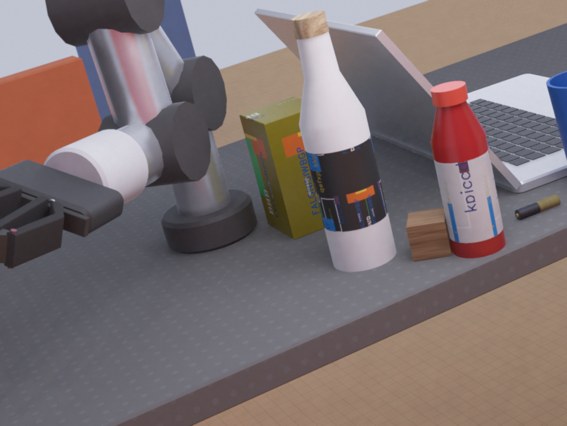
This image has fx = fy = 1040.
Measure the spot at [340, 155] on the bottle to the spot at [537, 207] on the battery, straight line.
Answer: 7.8in.
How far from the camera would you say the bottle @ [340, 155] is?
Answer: 35.6in.
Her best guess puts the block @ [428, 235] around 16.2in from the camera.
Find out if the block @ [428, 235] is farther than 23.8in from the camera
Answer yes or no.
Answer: Yes.
